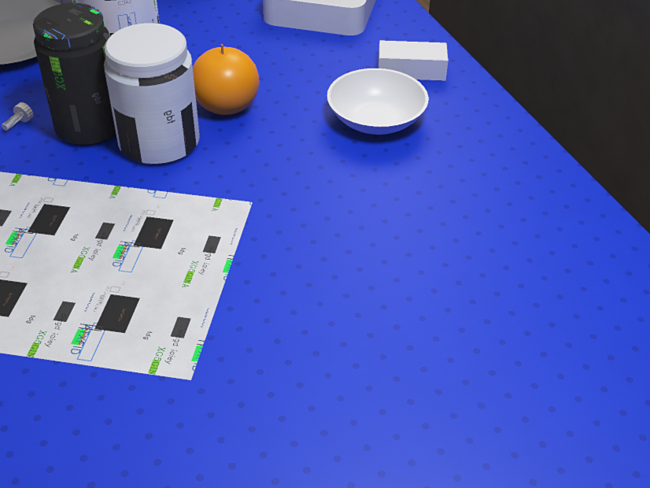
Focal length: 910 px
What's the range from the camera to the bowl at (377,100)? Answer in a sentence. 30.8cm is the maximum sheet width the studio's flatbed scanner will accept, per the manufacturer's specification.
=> Its depth is about 96.4cm.
